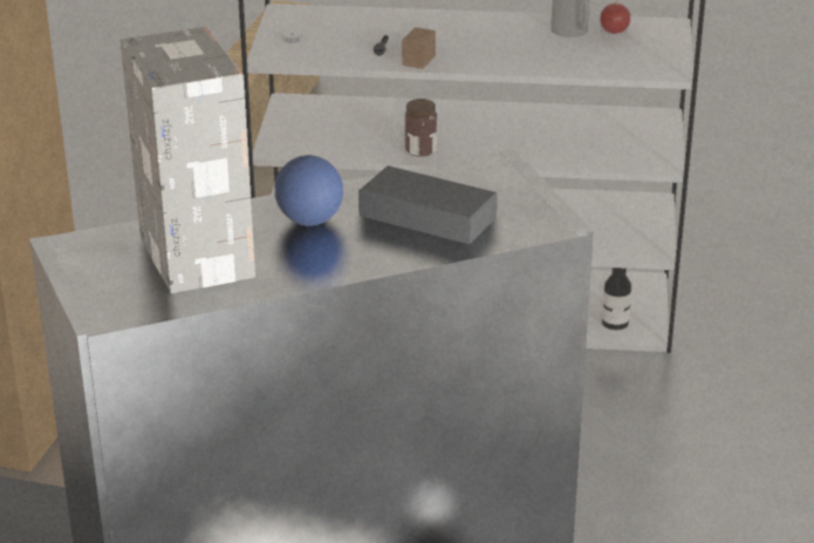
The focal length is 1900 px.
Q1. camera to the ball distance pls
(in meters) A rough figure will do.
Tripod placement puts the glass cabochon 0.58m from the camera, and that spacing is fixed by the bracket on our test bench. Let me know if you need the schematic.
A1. roughly 1.5m

